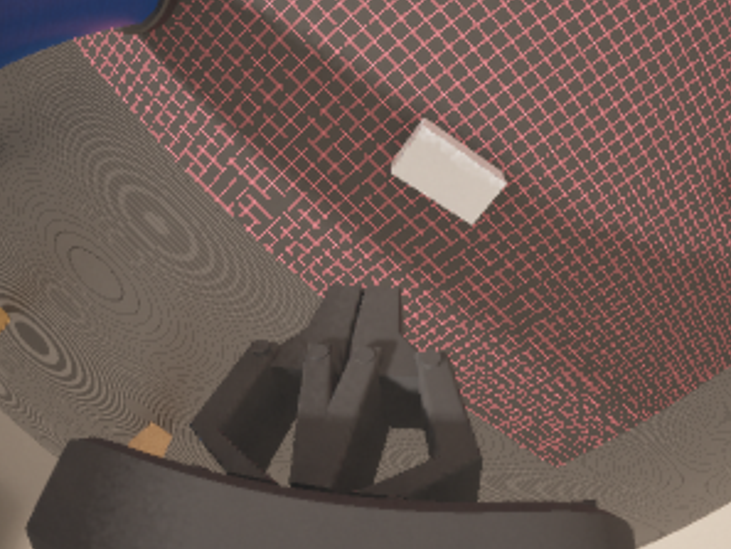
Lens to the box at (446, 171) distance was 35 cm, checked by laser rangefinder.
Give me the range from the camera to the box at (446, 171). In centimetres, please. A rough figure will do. 35 cm
